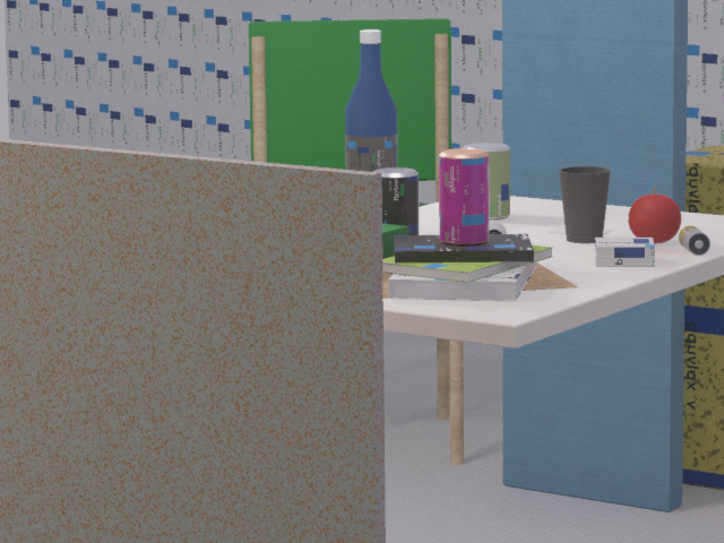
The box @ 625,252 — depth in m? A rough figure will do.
3.7

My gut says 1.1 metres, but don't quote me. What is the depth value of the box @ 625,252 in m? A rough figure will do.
3.7

